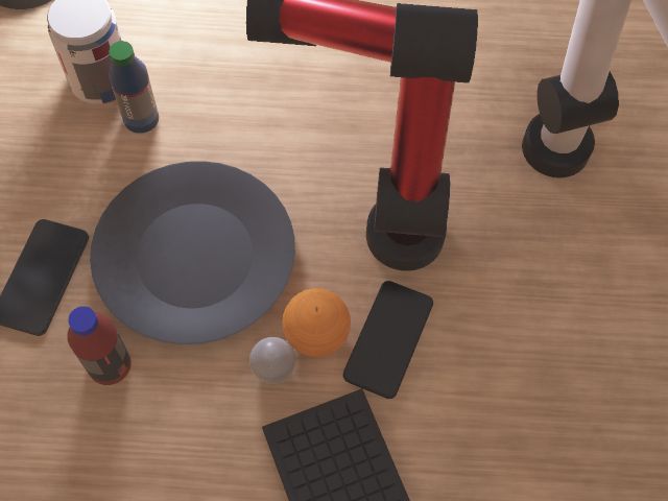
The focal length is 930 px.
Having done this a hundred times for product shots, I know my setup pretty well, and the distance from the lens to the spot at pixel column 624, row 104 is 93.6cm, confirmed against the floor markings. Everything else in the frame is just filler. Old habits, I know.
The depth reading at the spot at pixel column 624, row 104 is 93.6cm.
